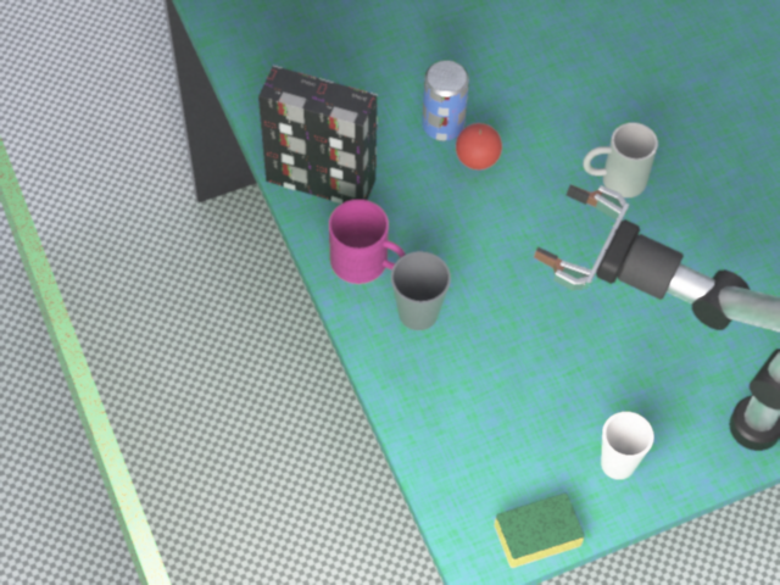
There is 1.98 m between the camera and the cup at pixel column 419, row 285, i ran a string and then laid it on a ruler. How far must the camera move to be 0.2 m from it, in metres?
1.78 m
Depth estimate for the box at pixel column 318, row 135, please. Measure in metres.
roughly 1.95 m
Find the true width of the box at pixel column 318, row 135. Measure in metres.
roughly 0.15 m
